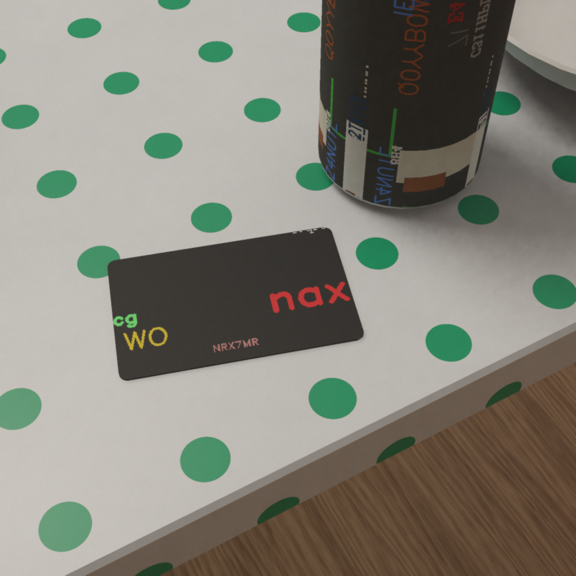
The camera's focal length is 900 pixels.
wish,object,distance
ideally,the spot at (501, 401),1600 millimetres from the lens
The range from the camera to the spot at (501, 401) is 1326 millimetres.
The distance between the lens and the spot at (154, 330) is 315 millimetres.
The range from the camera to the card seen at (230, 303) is 322 millimetres.
